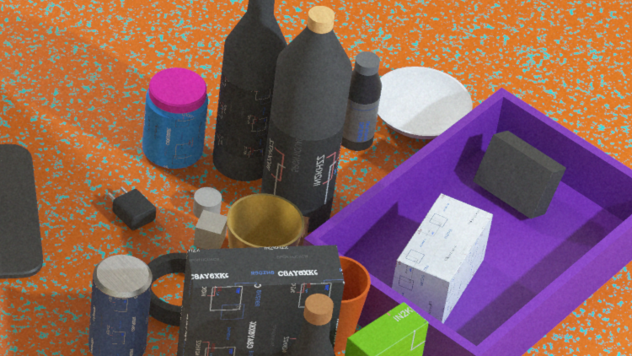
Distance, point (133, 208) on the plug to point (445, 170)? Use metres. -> The distance is about 0.4 meters.
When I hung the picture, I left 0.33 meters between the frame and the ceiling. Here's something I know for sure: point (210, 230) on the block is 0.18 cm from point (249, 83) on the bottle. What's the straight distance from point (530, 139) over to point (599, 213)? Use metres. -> Around 0.13 meters, point to point.
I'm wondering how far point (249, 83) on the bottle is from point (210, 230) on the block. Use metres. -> About 0.18 meters, going by the photo. Is 0.18 cm a typo?
